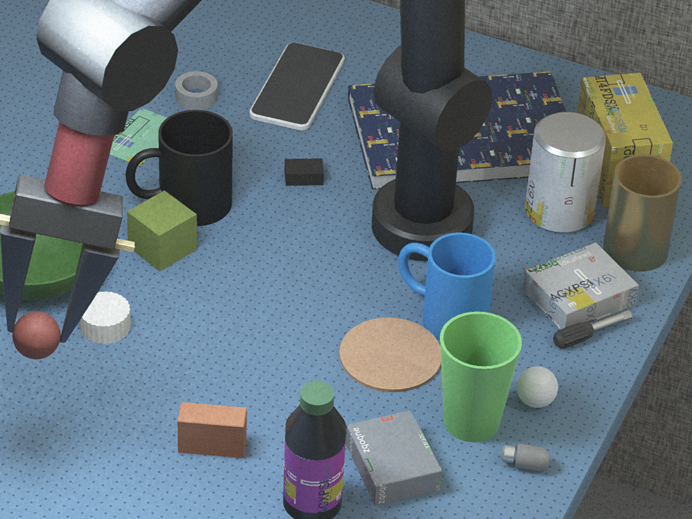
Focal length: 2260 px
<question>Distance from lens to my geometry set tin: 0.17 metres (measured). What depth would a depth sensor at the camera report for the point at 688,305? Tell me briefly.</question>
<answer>Roughly 2.86 metres from the viewpoint.</answer>
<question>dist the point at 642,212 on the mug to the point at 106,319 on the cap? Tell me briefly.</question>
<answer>About 0.55 metres.</answer>
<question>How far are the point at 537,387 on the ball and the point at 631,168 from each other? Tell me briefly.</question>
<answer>Estimated: 0.29 metres.</answer>
